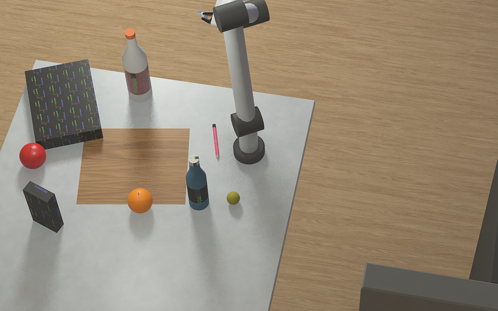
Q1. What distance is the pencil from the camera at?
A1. 3.78 meters from the camera.

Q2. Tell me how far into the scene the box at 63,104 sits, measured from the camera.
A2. 3.83 meters, roughly.

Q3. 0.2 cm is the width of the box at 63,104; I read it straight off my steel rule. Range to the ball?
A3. Around 3.63 meters.

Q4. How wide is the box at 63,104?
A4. It looks closer to 0.2 meters, so I'd double-check that 0.2 cm.

